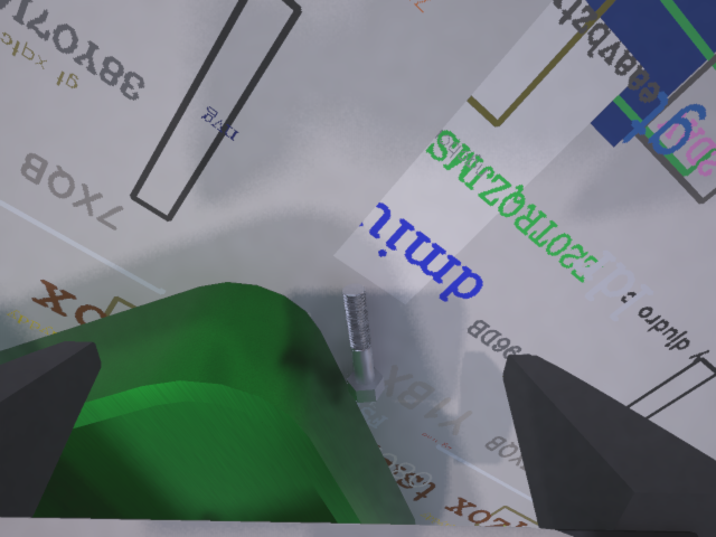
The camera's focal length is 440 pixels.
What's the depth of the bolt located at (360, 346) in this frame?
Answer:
15.9 centimetres
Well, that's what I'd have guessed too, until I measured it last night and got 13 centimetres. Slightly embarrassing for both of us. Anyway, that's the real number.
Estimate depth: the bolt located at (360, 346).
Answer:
13 centimetres
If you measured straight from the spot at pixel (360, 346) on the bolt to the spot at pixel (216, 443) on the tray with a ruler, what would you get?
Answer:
7.2 centimetres
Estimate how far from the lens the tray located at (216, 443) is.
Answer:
15.9 centimetres
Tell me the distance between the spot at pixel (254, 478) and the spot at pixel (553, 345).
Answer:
12 centimetres
